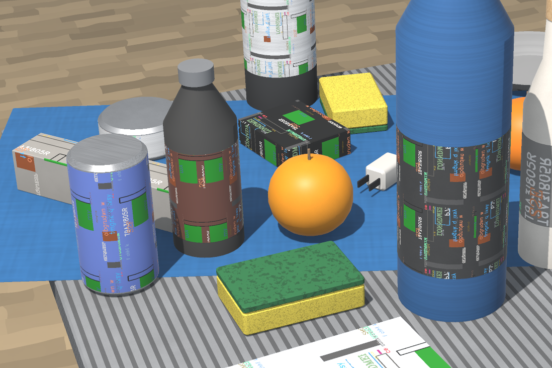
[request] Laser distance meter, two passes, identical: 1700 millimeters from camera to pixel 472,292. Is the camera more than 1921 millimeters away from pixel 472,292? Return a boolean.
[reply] False
